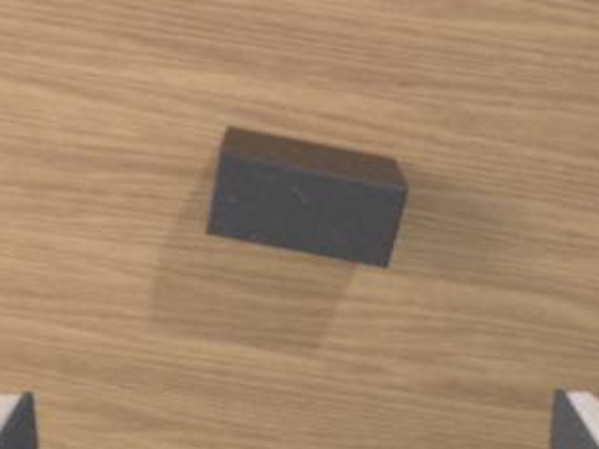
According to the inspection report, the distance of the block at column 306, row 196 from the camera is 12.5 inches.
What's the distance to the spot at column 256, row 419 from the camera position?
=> Approx. 16 inches.
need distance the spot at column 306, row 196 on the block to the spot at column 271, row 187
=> Approx. 0.6 inches.
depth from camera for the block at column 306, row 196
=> 12.5 inches.
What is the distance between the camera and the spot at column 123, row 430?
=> Approx. 16.1 inches.
